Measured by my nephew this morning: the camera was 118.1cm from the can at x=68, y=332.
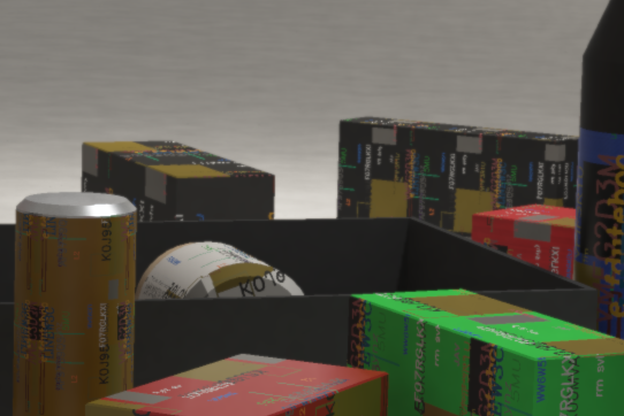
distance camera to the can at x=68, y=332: 118.1cm
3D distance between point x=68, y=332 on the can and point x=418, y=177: 83.7cm
